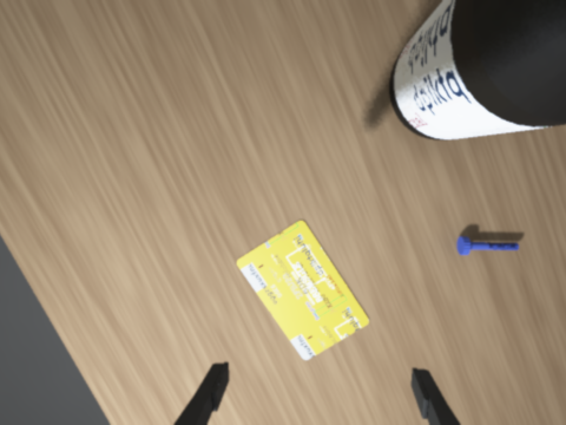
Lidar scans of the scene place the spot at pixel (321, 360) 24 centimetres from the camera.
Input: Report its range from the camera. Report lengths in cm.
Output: 24 centimetres.
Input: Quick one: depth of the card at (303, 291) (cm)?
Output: Approximately 23.2 centimetres.
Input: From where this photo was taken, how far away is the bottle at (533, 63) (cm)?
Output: Approximately 8.9 centimetres.
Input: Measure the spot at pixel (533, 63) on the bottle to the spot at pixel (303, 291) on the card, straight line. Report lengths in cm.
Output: Approximately 17.8 centimetres.
